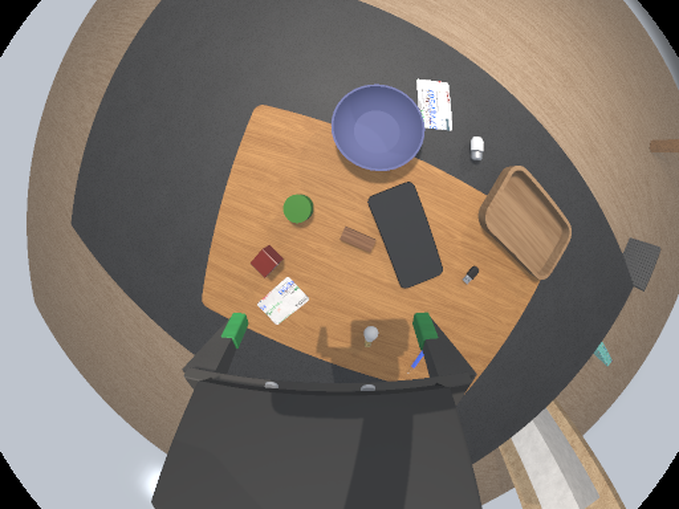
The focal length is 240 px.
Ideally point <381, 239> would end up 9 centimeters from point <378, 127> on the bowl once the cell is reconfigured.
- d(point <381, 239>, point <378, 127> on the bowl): 17 centimeters
